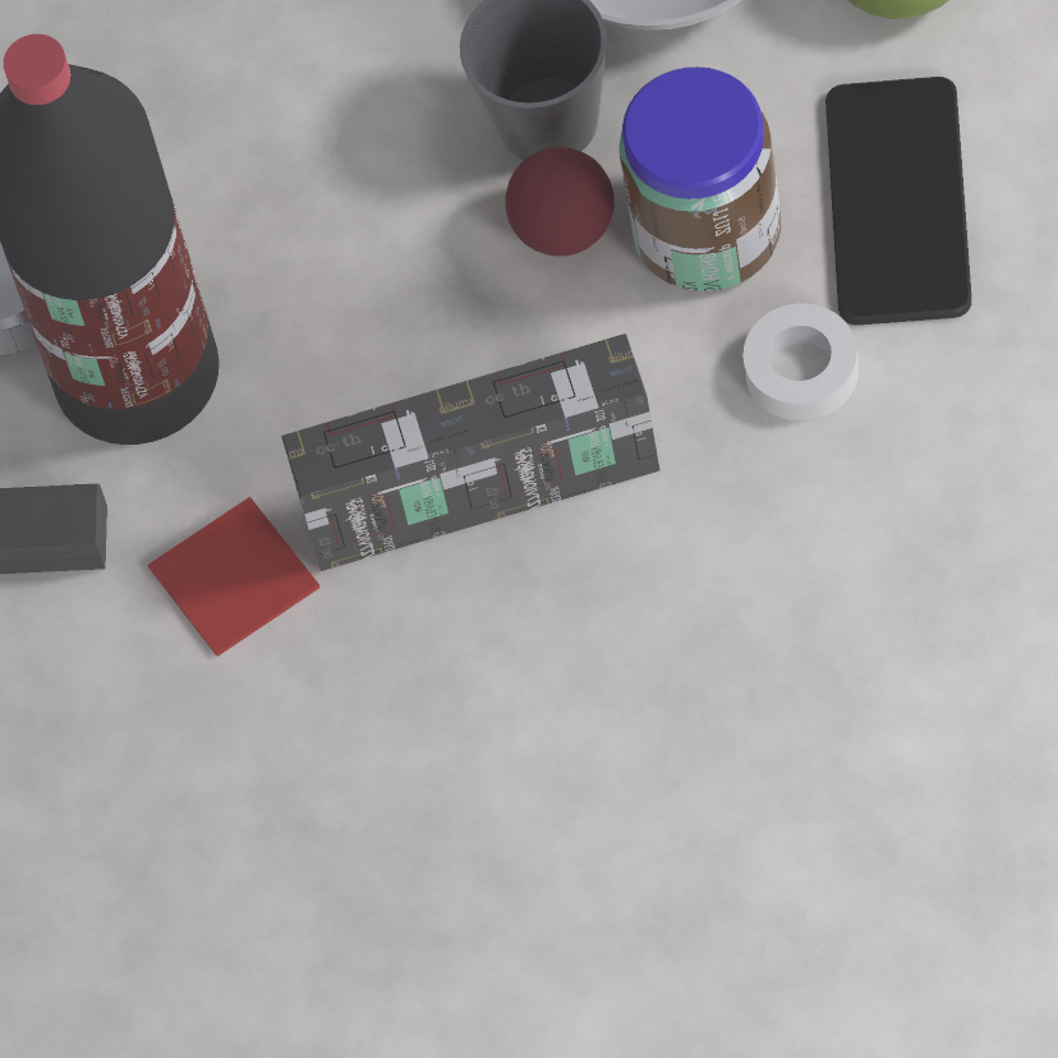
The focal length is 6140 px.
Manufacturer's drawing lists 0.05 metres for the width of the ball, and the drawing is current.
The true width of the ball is 0.05 metres.
